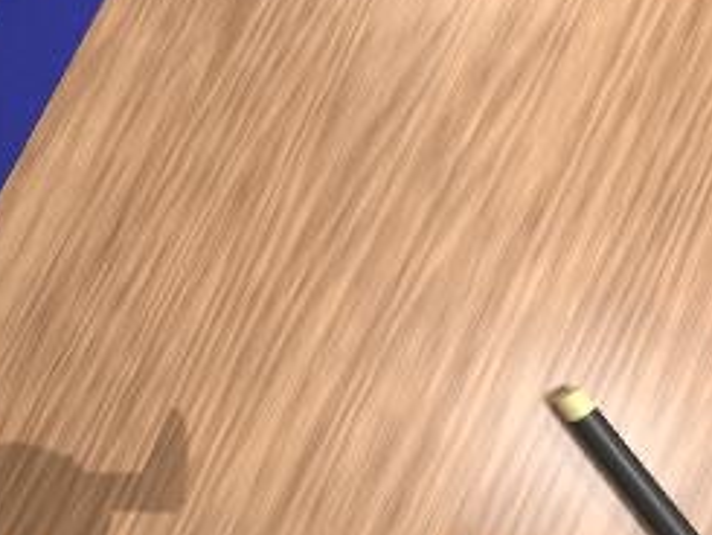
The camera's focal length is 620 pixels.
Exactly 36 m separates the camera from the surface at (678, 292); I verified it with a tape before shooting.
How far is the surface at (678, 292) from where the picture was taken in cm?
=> That 36 m doesn't fit this picture. I'd estimate 35.6 cm.
